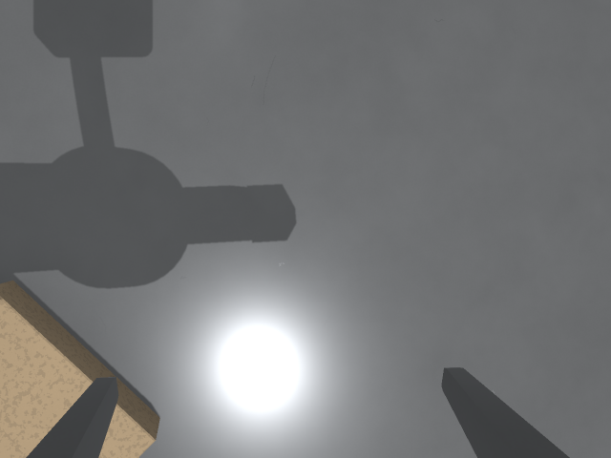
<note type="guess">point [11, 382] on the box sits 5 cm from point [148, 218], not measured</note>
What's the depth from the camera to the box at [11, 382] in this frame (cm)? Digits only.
21.9
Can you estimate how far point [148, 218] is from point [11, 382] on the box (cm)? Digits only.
11
